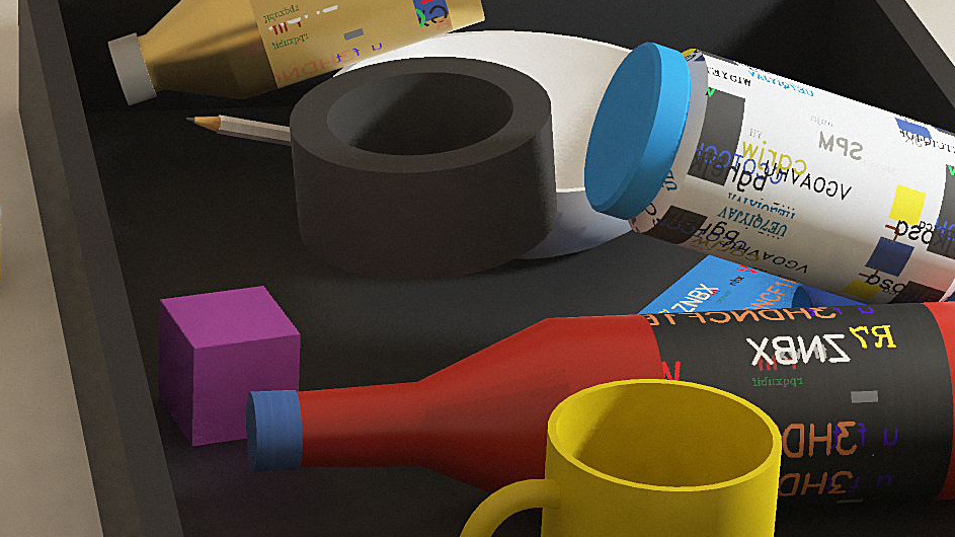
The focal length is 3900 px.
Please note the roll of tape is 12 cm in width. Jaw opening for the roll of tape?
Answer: 12 cm.
